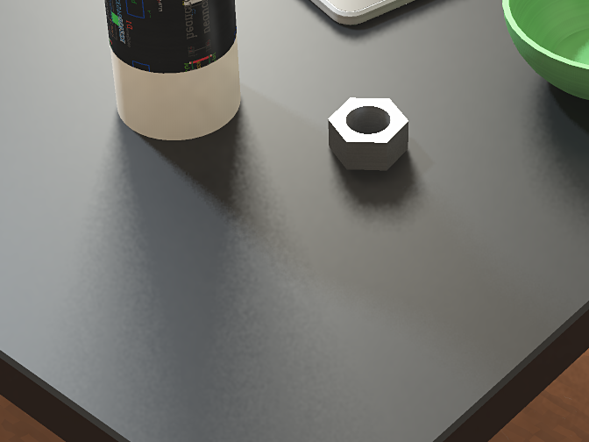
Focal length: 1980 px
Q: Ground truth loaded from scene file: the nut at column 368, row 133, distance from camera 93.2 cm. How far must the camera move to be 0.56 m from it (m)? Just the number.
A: 0.372
